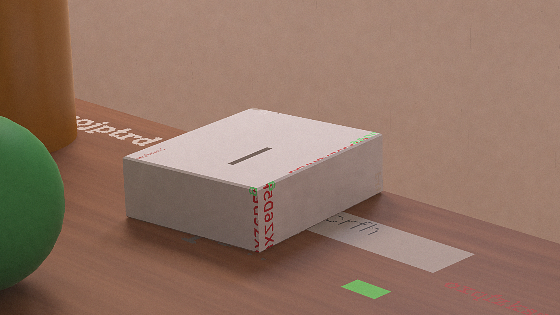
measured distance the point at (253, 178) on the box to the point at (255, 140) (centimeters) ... 4.7
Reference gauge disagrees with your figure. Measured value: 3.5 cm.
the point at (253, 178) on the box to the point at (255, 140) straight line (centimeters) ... 3.5
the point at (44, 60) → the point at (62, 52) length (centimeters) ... 1
